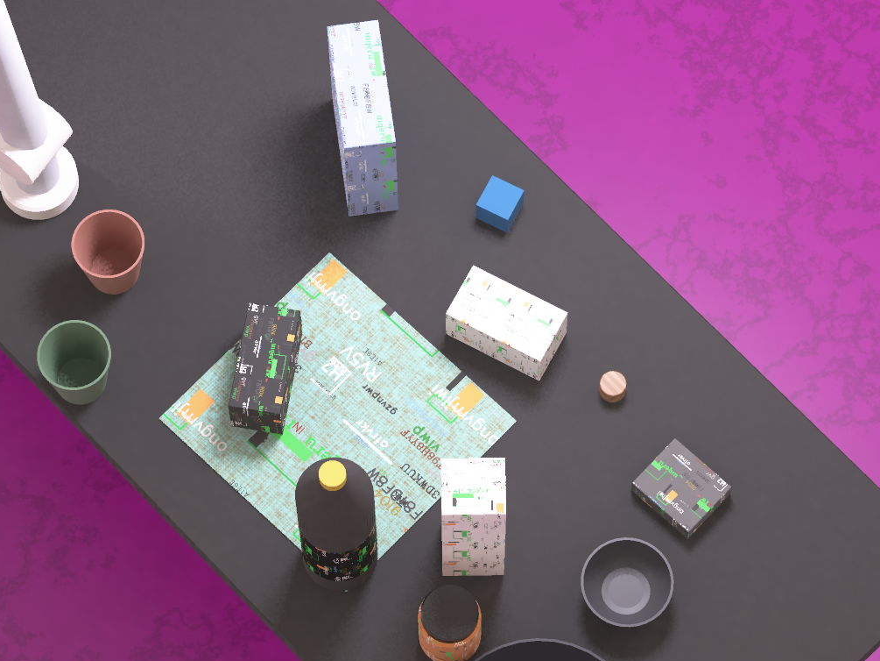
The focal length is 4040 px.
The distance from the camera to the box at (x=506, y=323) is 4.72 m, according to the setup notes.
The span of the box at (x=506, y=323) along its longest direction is 0.13 m.
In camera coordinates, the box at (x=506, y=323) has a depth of 4.72 m.
